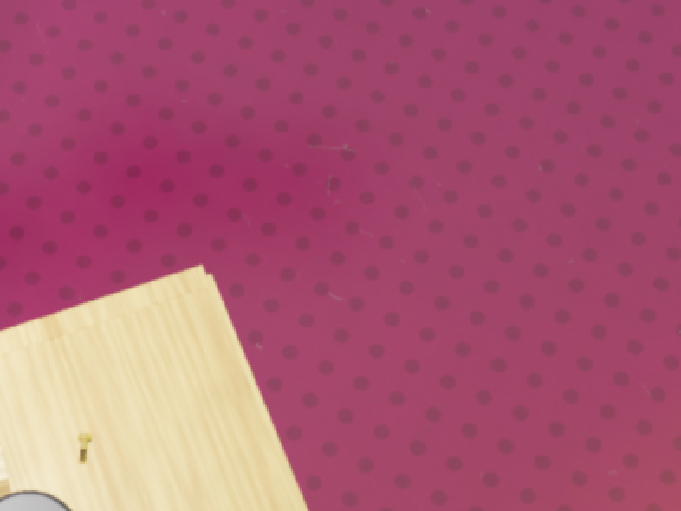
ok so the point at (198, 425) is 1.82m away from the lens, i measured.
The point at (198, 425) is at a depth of 1.82m.
